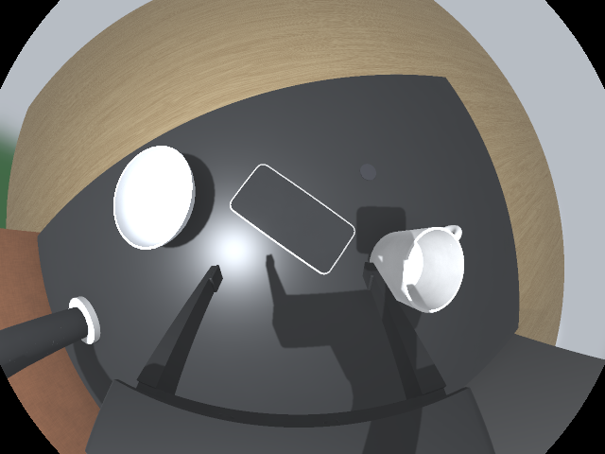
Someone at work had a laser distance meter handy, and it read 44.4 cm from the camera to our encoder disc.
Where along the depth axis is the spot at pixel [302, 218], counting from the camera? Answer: It's 24.7 cm away.
